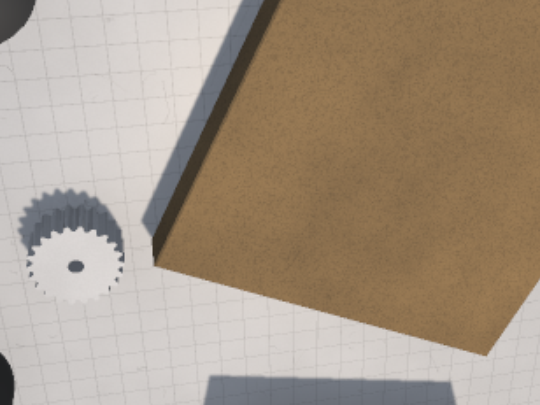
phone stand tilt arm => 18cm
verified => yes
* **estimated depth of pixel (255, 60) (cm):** 31.5
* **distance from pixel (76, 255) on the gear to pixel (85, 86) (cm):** 6.6
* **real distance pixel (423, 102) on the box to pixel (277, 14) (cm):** 6.7
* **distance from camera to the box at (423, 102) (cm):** 33.4
